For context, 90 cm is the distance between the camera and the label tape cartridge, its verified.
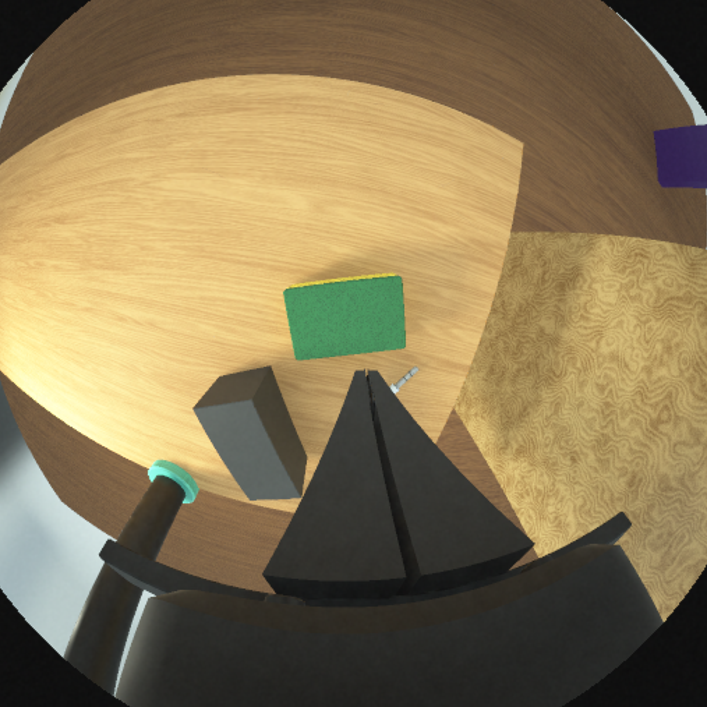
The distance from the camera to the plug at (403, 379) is 27 cm.
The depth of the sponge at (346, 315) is 21 cm.
